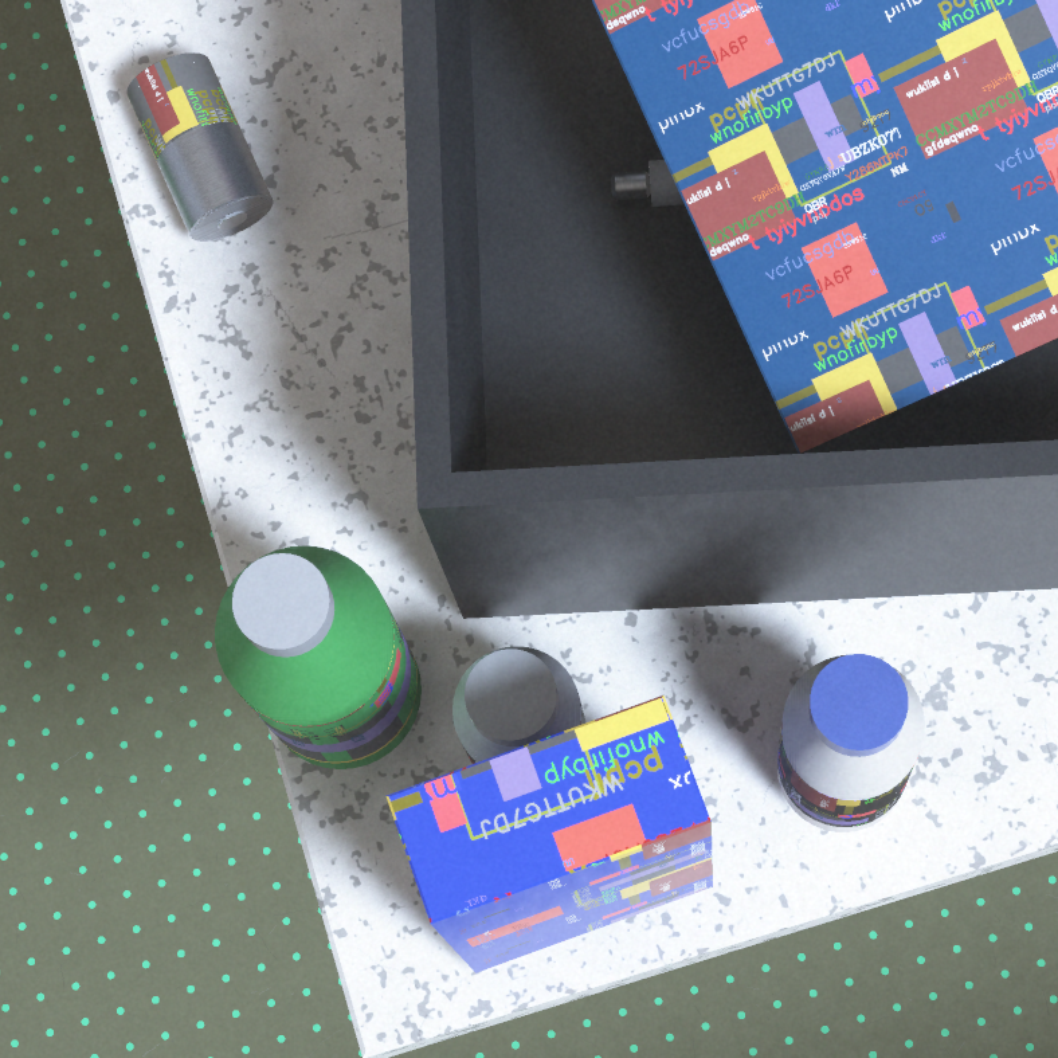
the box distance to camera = 90.3 centimetres.
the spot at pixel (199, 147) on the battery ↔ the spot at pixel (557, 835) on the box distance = 33.1 centimetres.
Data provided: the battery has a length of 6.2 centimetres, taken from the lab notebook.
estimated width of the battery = 2.9 centimetres.
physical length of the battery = 6.2 centimetres.
